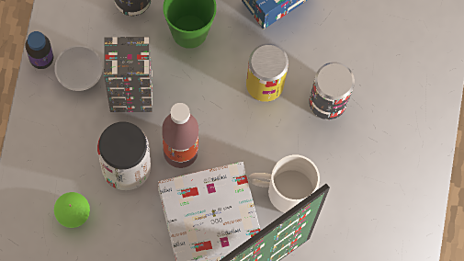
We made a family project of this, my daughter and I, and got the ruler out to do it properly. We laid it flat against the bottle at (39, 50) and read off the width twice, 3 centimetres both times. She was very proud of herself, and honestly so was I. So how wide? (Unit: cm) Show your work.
Real size ≈ 3.0 cm (from the question)
There's nothing to calculate: the width is 3.0 cm.
